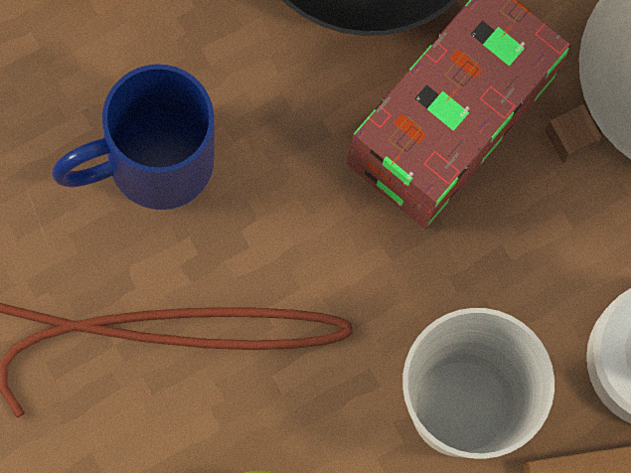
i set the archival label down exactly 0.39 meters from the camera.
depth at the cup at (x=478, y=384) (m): 1.51
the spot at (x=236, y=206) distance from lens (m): 1.53
